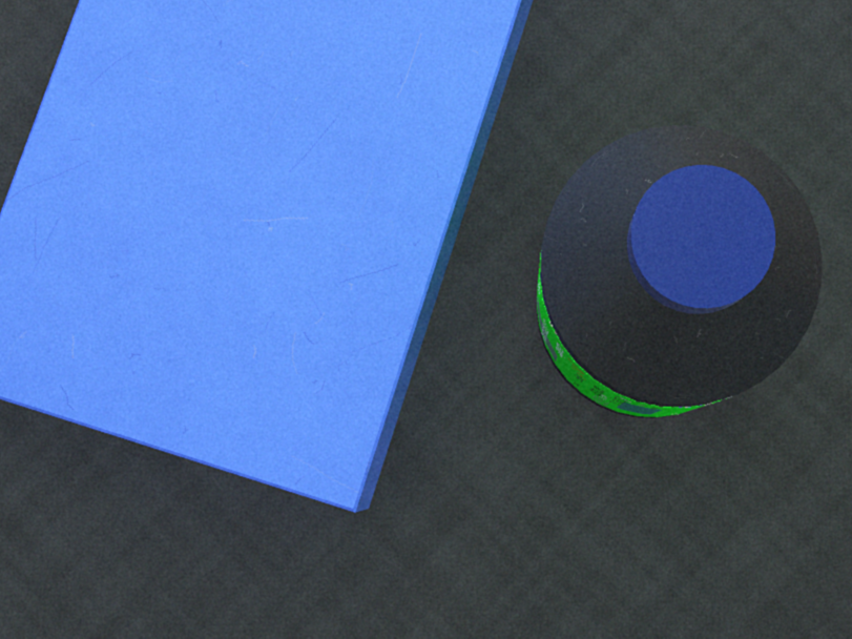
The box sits 45.9 centimeters from the camera.
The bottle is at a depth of 34 centimeters.
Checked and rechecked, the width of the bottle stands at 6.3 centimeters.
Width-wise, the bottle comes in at 6.3 centimeters.
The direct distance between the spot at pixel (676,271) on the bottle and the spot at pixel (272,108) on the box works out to 15.6 centimeters.
